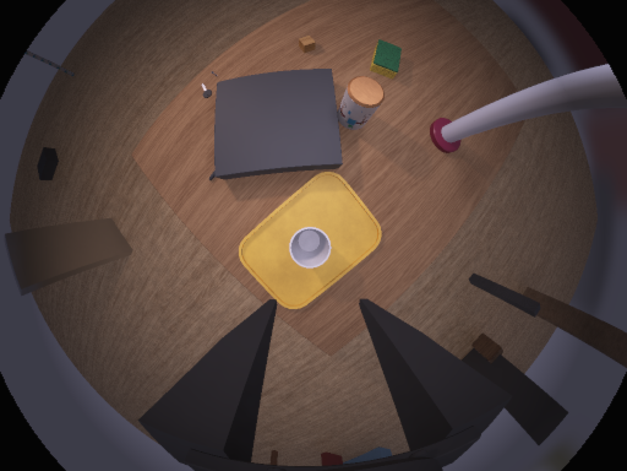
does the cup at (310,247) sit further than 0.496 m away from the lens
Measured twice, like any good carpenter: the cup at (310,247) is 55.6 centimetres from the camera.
Yes
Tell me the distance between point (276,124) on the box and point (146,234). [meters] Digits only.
1.777
